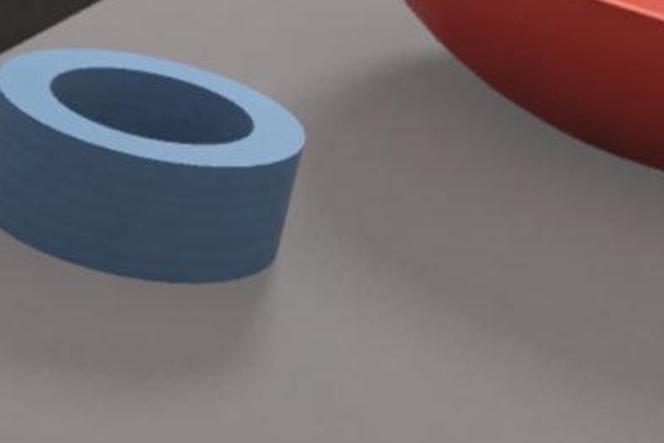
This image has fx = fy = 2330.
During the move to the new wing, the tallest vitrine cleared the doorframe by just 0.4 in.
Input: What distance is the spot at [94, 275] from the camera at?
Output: 13.4 in
